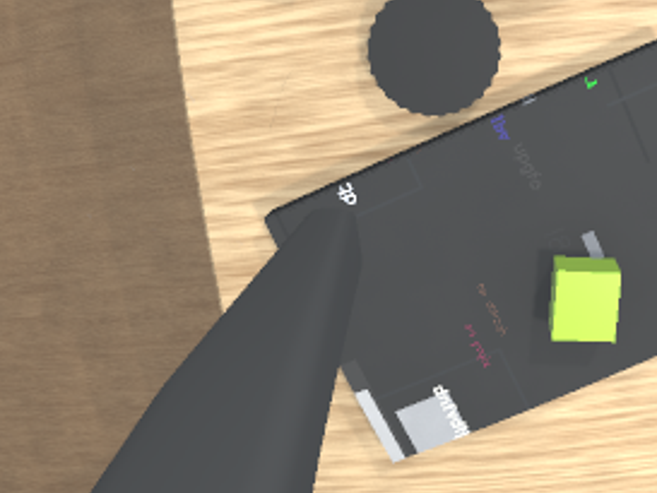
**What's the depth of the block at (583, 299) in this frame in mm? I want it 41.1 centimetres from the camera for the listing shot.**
about 346 millimeters

